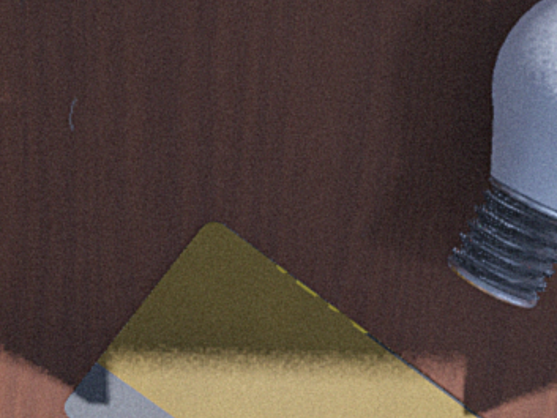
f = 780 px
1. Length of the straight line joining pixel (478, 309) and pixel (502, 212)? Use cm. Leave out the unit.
3.1
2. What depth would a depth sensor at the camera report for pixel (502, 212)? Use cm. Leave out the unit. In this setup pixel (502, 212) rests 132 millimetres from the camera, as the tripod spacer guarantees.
13.2
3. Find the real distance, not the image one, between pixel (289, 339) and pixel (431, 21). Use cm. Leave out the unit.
6.7
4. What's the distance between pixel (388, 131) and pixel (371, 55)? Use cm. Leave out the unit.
1.4
